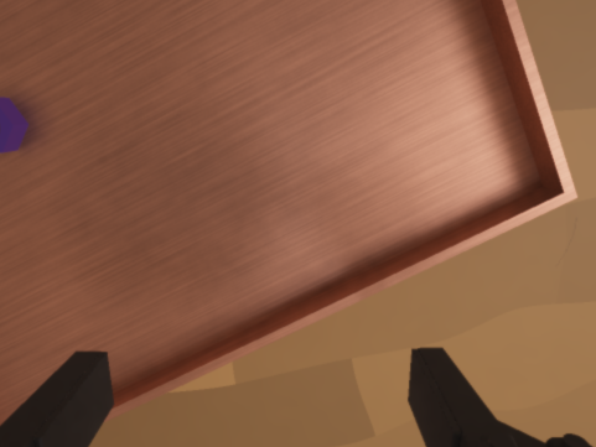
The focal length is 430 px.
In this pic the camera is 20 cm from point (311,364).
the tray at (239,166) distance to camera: 17.1 cm.
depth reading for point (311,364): 20 cm.
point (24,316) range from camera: 18.3 cm.
